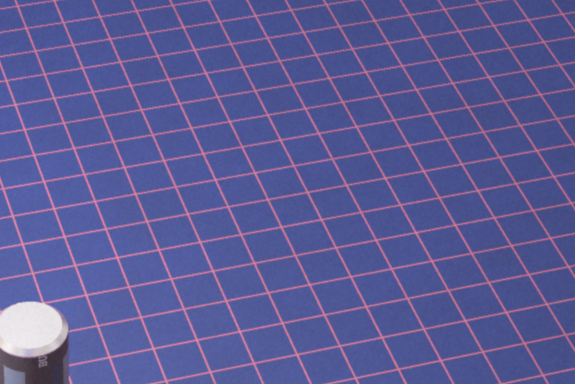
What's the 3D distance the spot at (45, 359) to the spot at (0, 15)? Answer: They're about 0.58m apart.
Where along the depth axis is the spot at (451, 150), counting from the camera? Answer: Around 1.74m.
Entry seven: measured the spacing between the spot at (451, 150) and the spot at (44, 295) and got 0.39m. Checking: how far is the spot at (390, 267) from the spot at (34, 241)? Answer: I get 0.29m.
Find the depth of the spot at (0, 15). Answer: 1.82m.
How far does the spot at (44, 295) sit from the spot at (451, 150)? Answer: Straight line: 0.39m.
